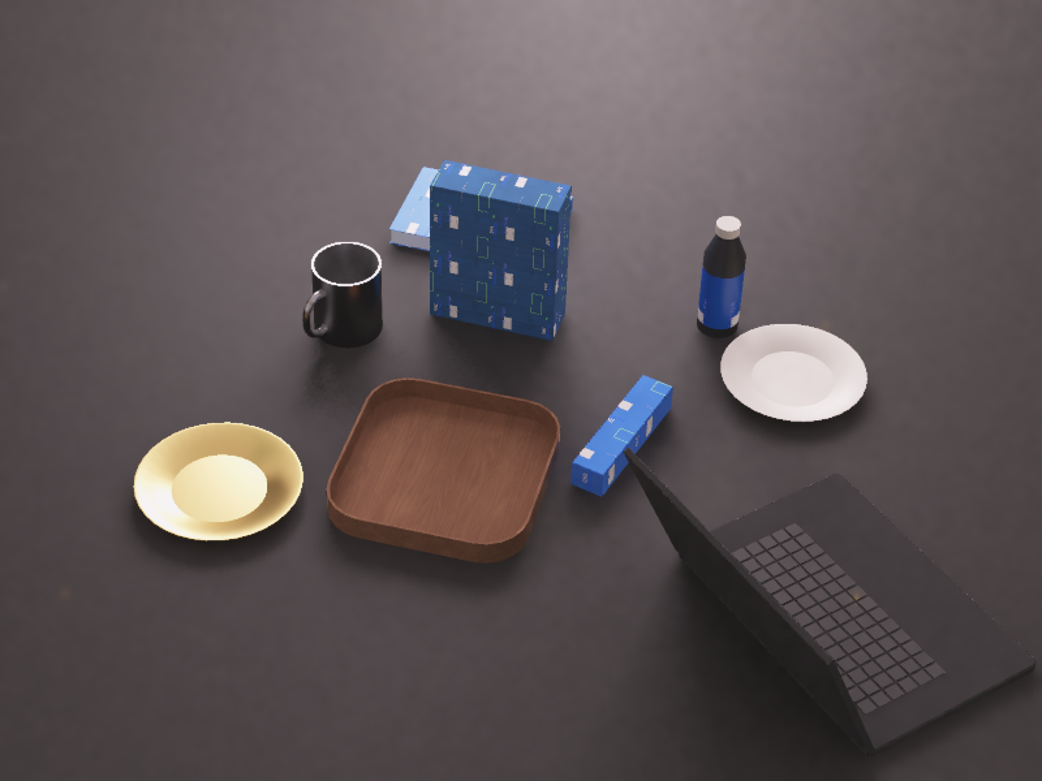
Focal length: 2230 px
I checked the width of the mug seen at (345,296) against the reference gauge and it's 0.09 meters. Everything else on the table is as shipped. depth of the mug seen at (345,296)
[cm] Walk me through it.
Physical span = 9.0 cm (as stated)
Edges: (313, 294), (380, 294)
Apparent span = 380 - 313 = 67 px
Depth = focal length * physical span / apparent span = 2230 * 9.0 / 67 = 299.6 cm
